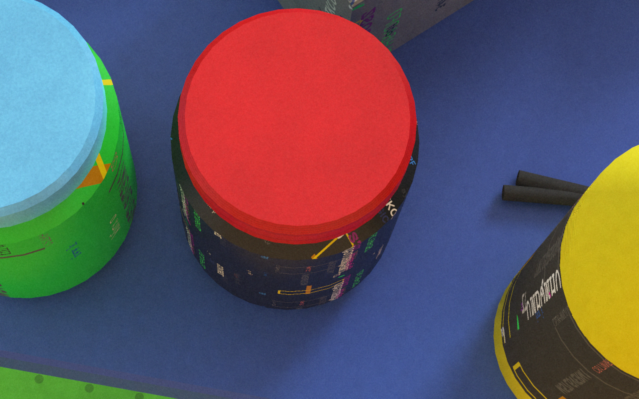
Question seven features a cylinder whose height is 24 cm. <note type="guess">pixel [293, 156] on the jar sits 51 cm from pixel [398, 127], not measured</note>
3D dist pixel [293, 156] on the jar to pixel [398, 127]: 3.1 cm.
